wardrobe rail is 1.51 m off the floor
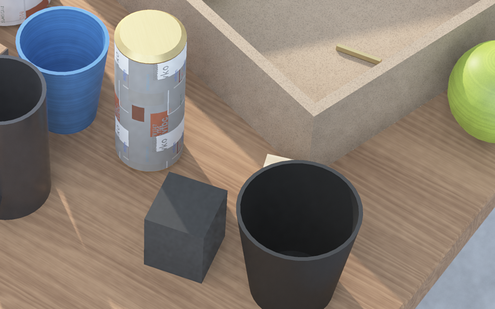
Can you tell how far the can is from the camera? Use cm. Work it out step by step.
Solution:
True size ≈ 5.2 cm
Endpoints: (114, 90), (185, 90)
Apparent size = 185 − 114 = 71 px
Focal length ≈ 2020 px
Depth = focal length × true size ÷ apparent size = 2020 × 5.2 ÷ 71 = 147.9 cm
